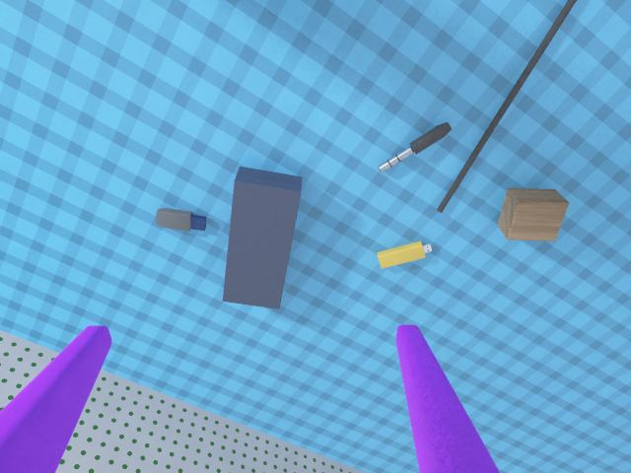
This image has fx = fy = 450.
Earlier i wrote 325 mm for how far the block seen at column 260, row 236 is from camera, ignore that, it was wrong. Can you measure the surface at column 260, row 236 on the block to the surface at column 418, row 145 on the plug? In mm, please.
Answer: 141 mm.
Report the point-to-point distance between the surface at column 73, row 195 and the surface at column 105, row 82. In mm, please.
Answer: 104 mm.
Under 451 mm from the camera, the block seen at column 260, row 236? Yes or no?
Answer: Yes.
